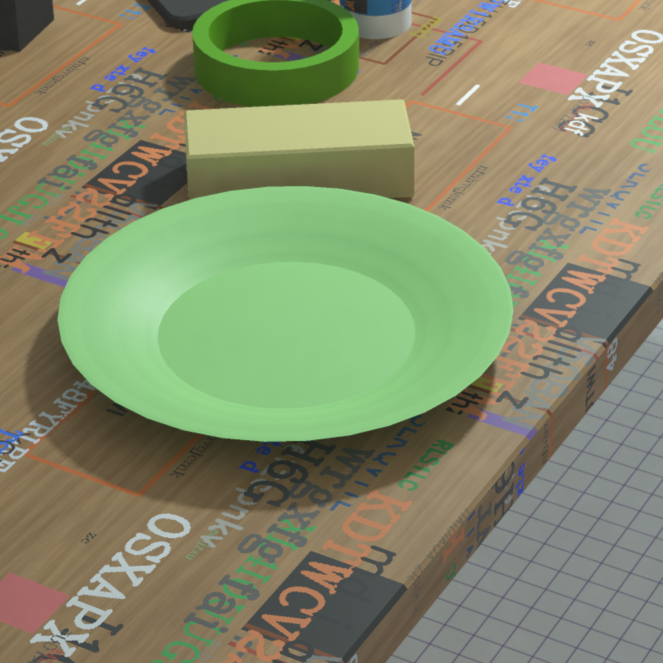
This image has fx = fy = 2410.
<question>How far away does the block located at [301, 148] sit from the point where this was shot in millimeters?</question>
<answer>1237 millimetres</answer>
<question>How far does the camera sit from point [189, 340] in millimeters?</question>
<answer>1147 millimetres</answer>
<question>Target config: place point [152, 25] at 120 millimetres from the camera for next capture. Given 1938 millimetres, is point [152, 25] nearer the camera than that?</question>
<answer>yes</answer>
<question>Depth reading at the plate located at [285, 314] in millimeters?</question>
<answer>1164 millimetres</answer>
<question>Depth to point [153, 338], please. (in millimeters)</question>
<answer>1147 millimetres</answer>
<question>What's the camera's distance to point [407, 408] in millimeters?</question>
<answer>1077 millimetres</answer>
